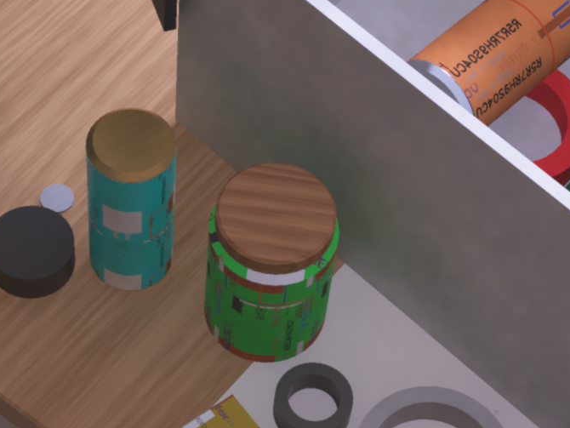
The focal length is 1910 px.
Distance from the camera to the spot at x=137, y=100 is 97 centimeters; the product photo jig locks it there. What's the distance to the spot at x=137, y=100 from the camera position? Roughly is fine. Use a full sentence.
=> The spot at x=137, y=100 has a depth from the camera of 97 centimeters.
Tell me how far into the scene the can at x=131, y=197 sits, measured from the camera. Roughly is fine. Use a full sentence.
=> The can at x=131, y=197 has a depth from the camera of 84 centimeters.
